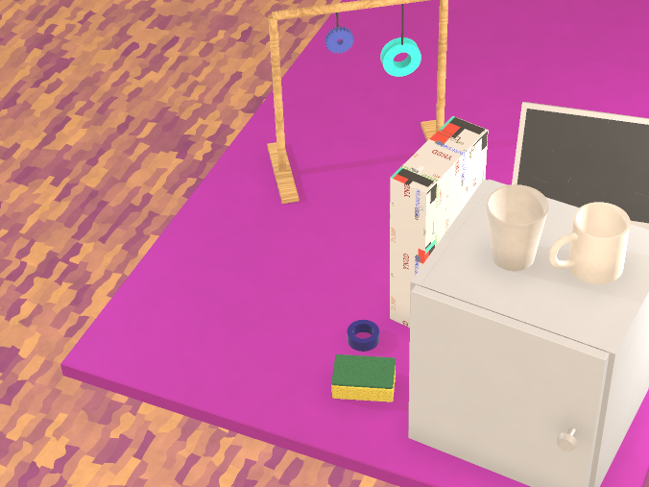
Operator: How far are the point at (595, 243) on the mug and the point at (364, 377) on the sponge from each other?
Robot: ~0.46 metres.
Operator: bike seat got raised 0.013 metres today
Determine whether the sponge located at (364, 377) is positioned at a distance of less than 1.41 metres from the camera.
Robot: Nope.
